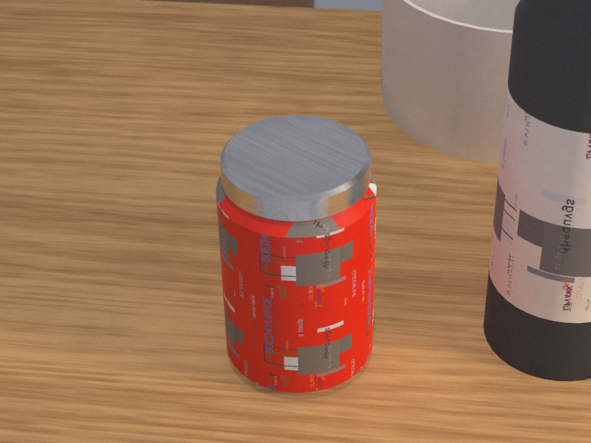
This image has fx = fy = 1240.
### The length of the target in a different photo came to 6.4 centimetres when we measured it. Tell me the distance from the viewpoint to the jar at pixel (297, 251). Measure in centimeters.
56.4 centimetres.

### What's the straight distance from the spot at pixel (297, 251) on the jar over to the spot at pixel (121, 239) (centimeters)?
19.6 centimetres.

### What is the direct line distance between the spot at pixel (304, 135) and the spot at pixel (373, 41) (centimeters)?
33.9 centimetres.

